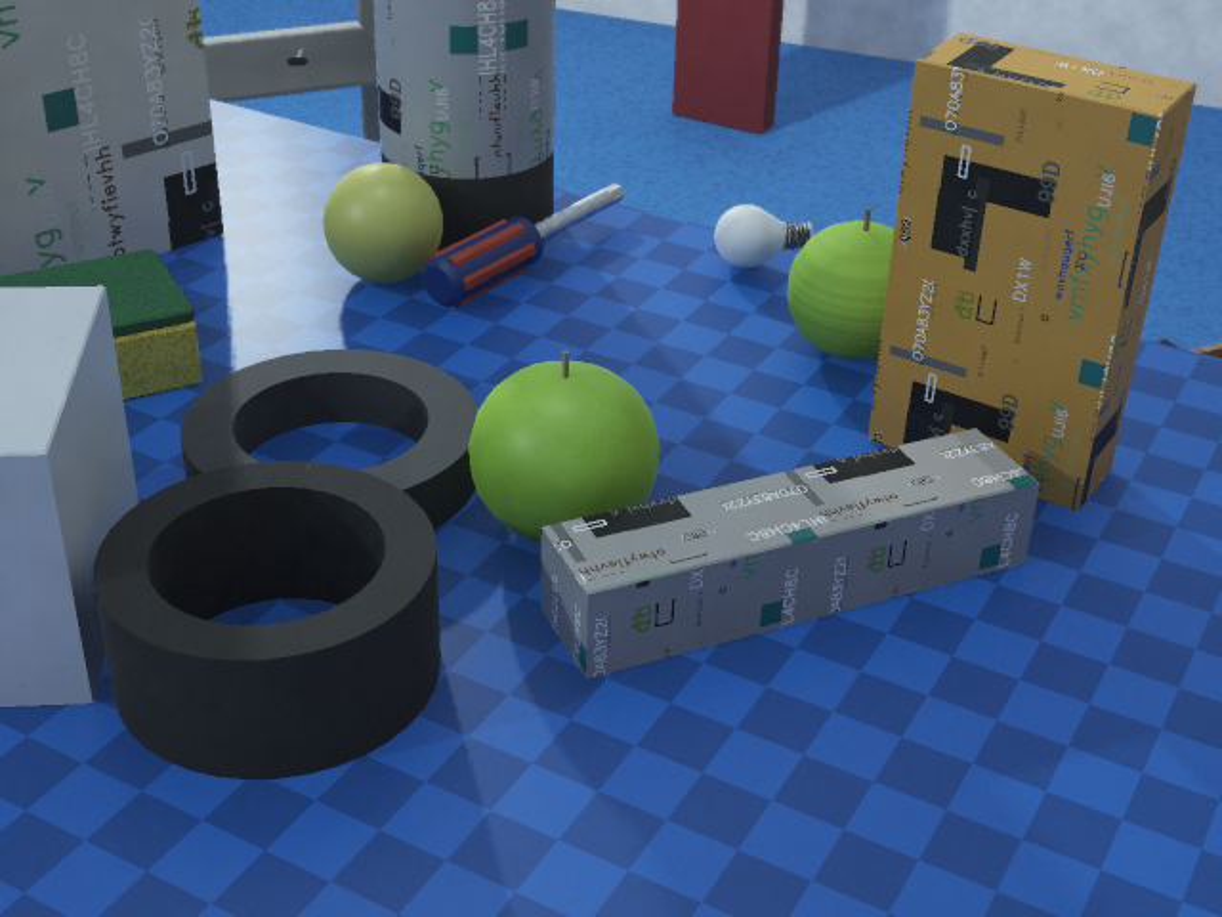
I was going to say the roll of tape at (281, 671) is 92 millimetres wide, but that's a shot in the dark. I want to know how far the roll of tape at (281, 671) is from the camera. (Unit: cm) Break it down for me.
Real size ≈ 10.4 cm
Edge pixels: (101, 626), (437, 613)
Apparent size = sqrt((437 - 101)^2 + (626 - 613)^2) = 336 px
Focal length ≈ 1680 px
Distance from the camera = focal length * real size / apparent size = 1680 * 10.4 / 336 = 52.0 cm
